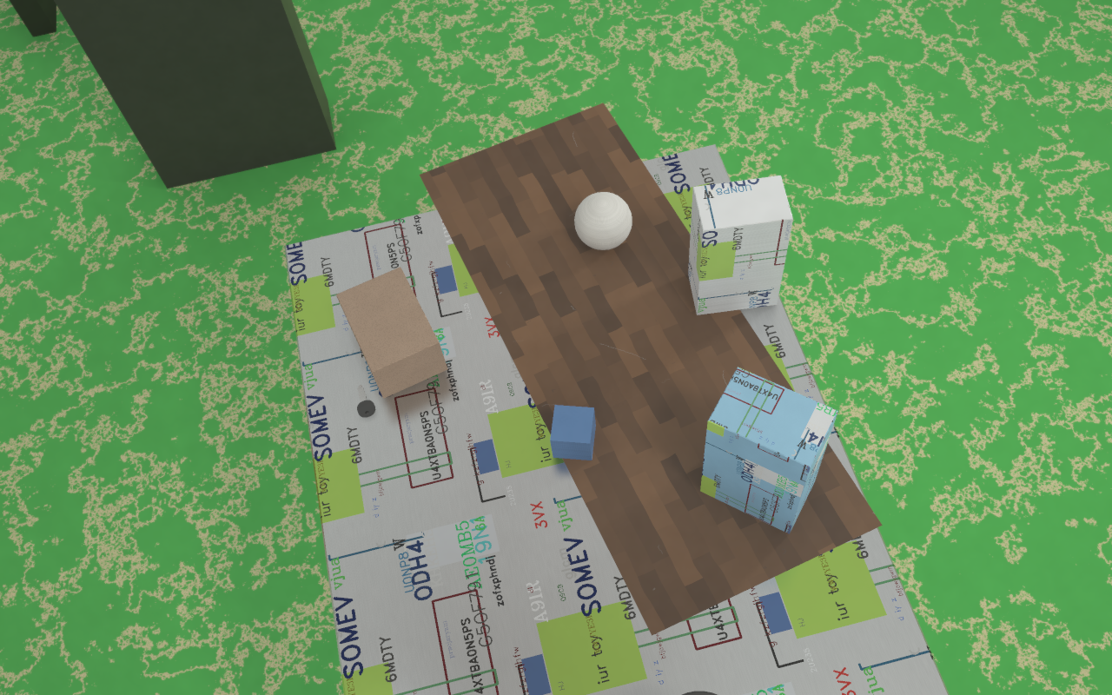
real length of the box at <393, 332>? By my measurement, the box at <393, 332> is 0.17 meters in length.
0.17 meters.
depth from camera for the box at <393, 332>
1.553 meters.
